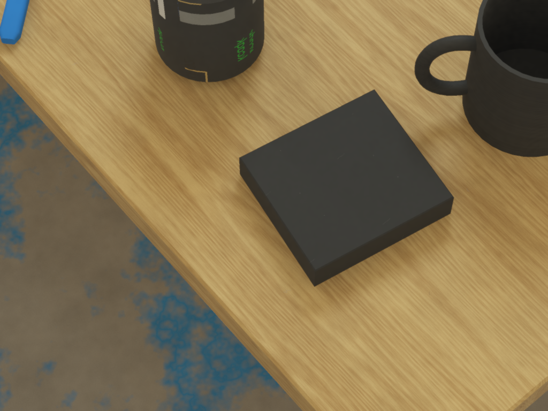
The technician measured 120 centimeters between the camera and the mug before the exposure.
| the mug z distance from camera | 120 centimeters. |
